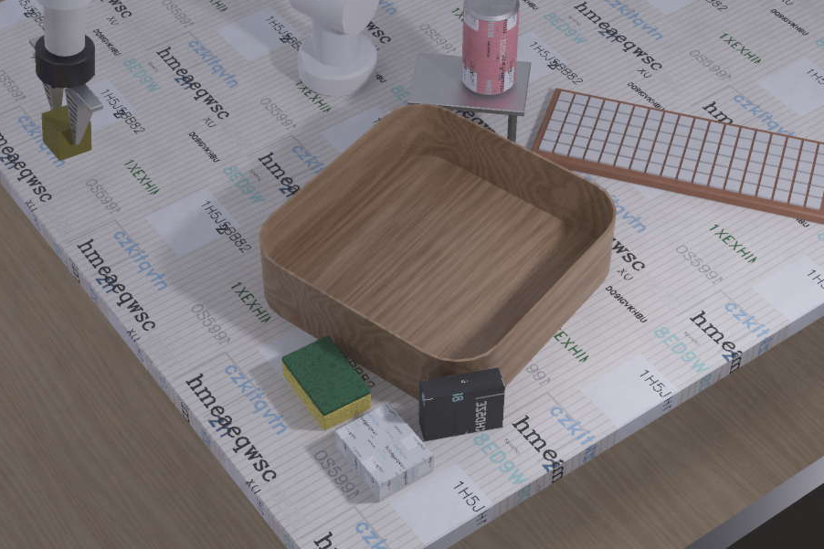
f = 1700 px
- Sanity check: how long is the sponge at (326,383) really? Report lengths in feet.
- about 0.3ft
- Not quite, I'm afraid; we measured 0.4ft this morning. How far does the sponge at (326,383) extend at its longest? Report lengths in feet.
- 0.4ft
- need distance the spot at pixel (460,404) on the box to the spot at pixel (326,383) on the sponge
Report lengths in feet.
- about 0.6ft
